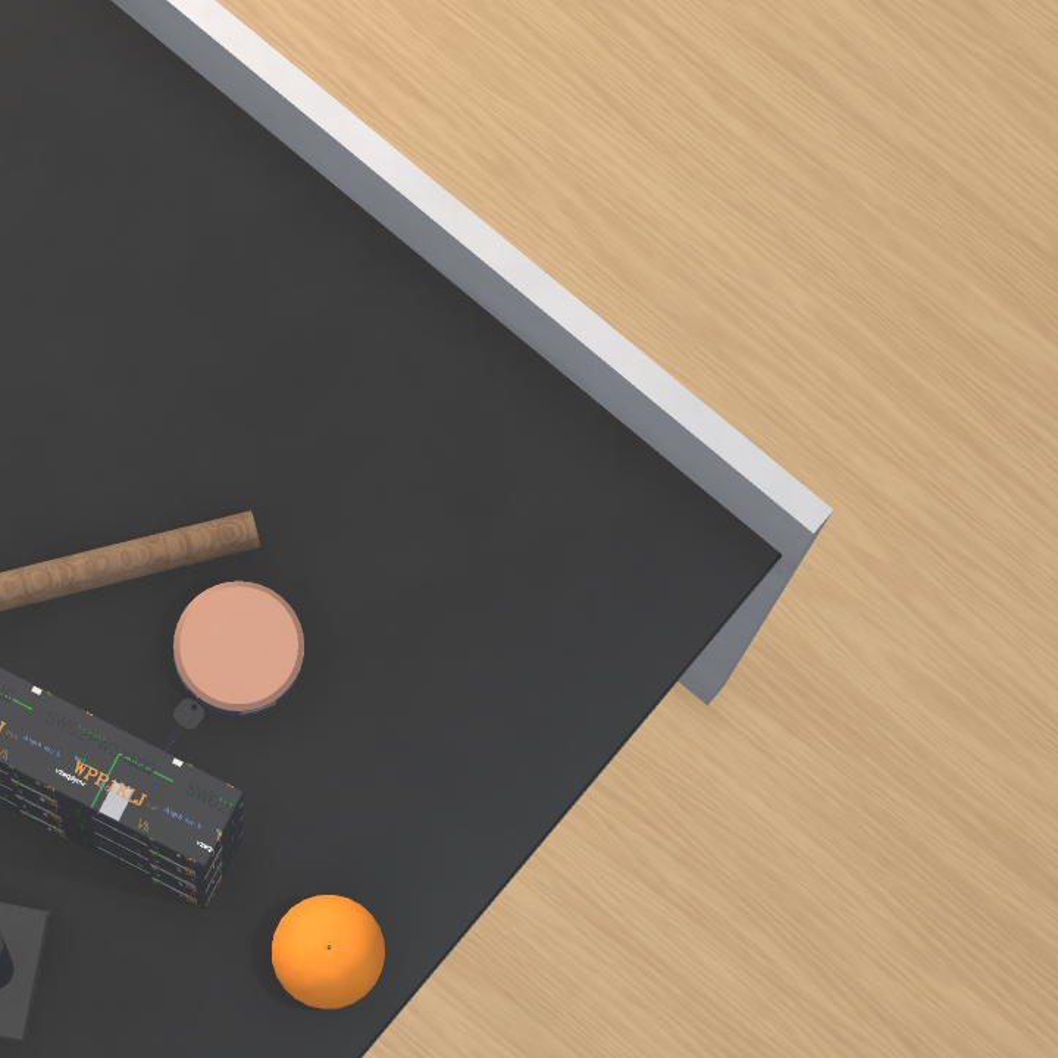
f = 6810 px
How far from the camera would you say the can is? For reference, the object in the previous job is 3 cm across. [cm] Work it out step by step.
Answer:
Actual span ~ 8.4 cm
Endpoints: (174, 648), (303, 648)
Apparent span = 303 - 174 = 129 px
Depth = focal length * actual span / apparent span = 6810 * 8.4 / 129 = 443.4 cm
